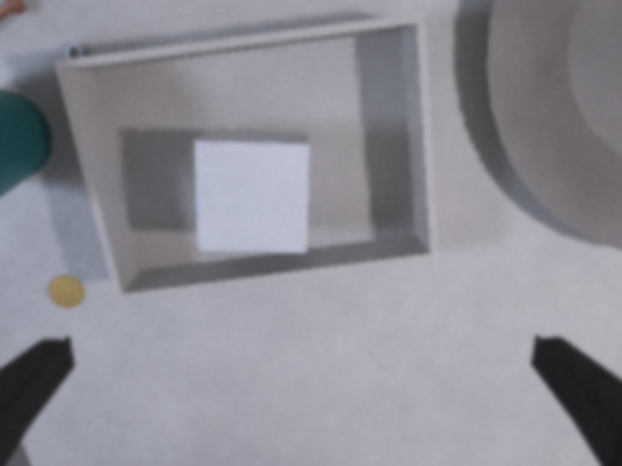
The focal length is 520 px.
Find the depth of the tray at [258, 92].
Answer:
The camera is separated from the tray at [258, 92] by 0.319 m.
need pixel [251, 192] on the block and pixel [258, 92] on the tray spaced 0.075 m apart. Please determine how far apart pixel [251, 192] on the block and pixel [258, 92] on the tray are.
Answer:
A string stretched from pixel [251, 192] on the block to pixel [258, 92] on the tray would measure 0.077 m.
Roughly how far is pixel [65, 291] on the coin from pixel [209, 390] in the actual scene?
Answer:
In the real scene, pixel [65, 291] on the coin and pixel [209, 390] are separated by 0.121 m, point to point.
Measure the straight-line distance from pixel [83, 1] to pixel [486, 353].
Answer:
The straight-line distance between pixel [83, 1] and pixel [486, 353] is 0.349 m.
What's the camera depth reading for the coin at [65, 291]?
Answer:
The coin at [65, 291] sits 0.35 m from the camera.
